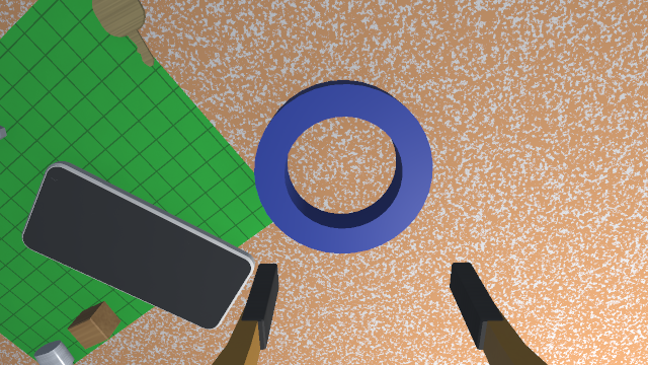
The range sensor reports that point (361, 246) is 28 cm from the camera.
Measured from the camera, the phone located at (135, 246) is 29.8 cm away.
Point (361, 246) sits 28 cm from the camera.
